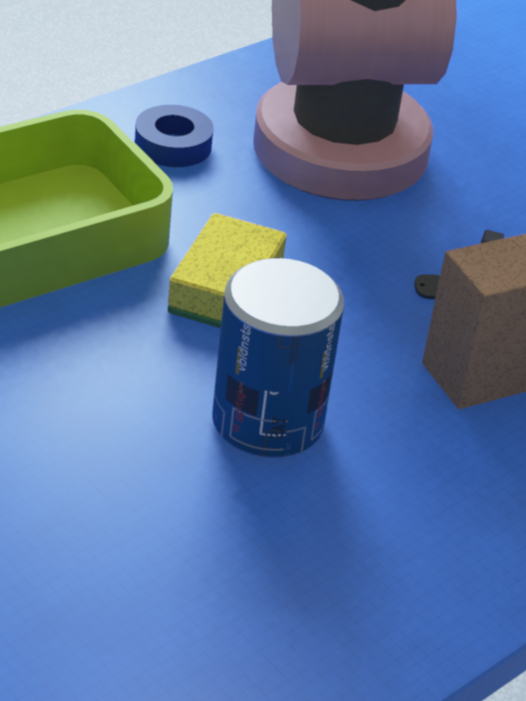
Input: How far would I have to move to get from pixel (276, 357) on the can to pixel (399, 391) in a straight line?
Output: 150 mm
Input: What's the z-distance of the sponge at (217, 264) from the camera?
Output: 1144 mm
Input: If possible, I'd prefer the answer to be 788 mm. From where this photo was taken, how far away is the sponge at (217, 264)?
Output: 1144 mm
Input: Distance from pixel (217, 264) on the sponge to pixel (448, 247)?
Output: 199 mm
